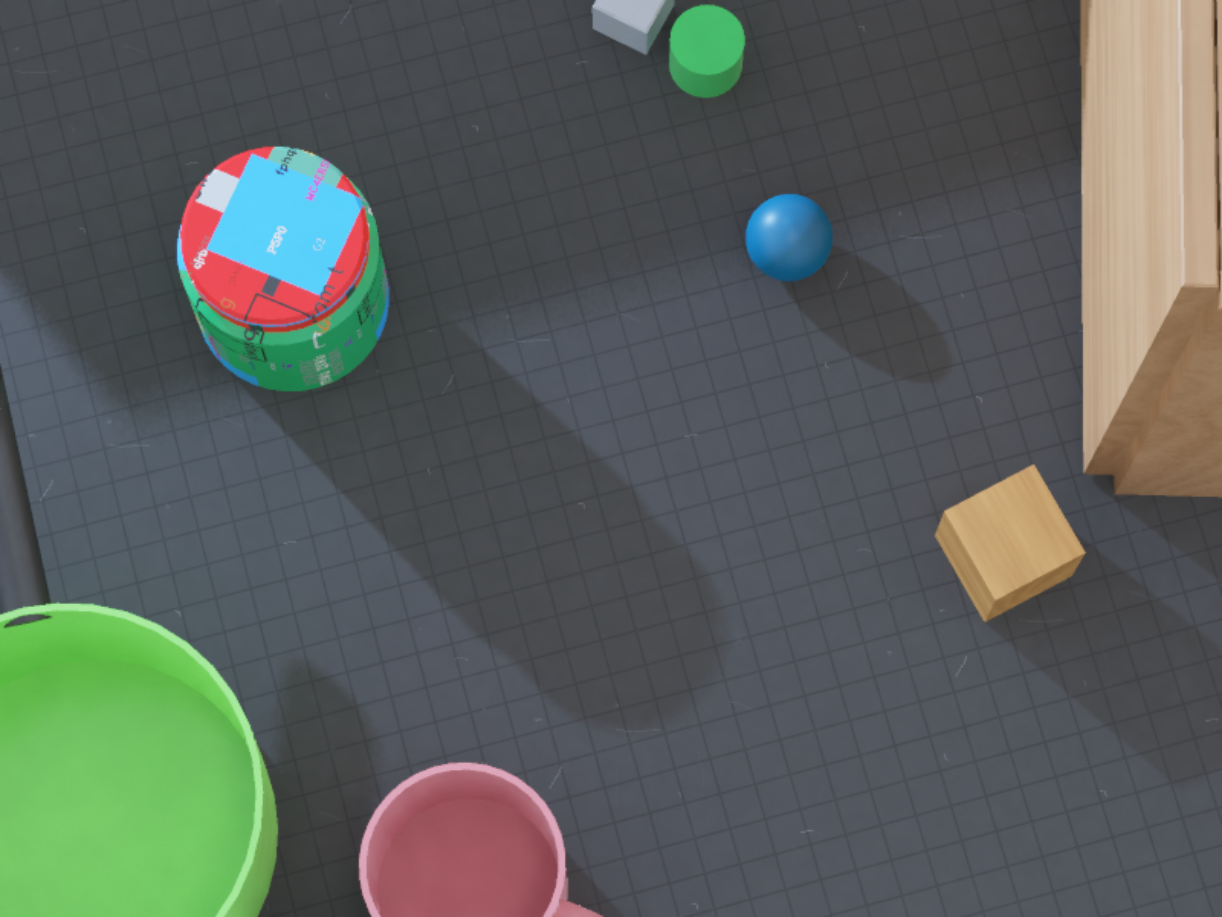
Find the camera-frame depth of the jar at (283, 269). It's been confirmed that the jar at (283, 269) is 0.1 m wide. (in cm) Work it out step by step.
True size = 10.0 cm (your figure)
Edges: (184, 288), (381, 249)
Size in pixels = √((381 - 184)² + (288 - 249)²) = 201 px
Focal length ≈ 3460 px
Depth = focal length · true size / size in pixels = 3460 · 10.0 / 201 = 172.1 cm
